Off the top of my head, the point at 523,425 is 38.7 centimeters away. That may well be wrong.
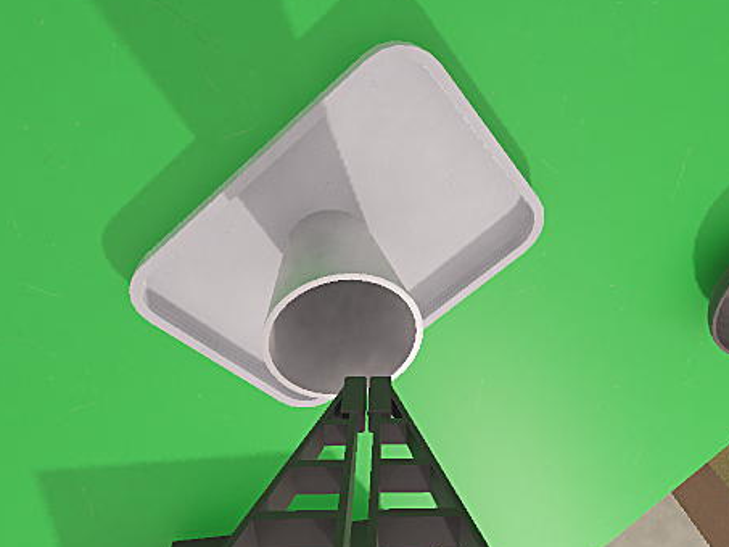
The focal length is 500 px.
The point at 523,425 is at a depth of 42.1 centimeters.
